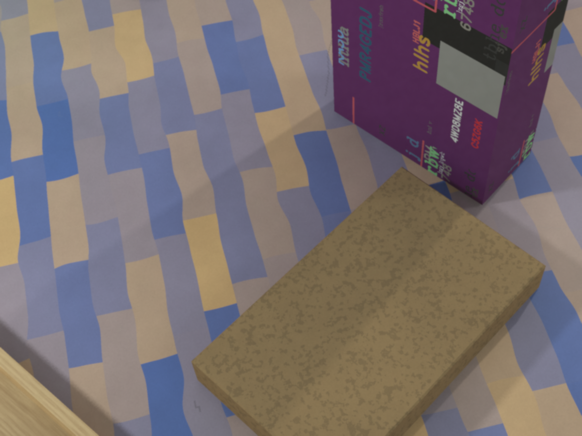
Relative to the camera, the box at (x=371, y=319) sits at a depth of 0.401m.
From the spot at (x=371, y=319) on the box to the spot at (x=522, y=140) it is 0.119m.
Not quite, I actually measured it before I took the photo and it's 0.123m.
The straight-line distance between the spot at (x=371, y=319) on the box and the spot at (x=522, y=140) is 0.123m.
